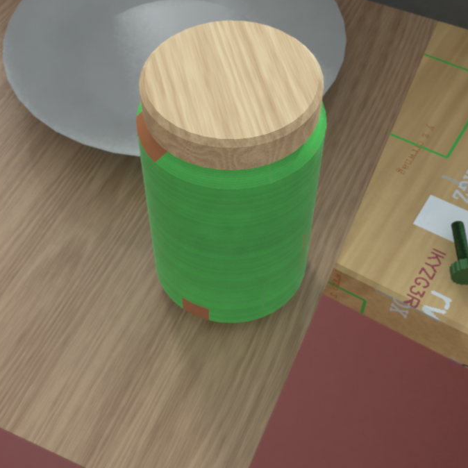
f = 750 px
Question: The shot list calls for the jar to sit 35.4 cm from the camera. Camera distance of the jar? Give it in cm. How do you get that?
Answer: Real size ≈ 6.5 cm
Edge pixels: (142, 171), (319, 171)
Size in pixels = 319 - 142 = 177 px
Distance from the camera = focal length × real size / size in pixels = 750 × 6.5 / 177 = 27.5 cm
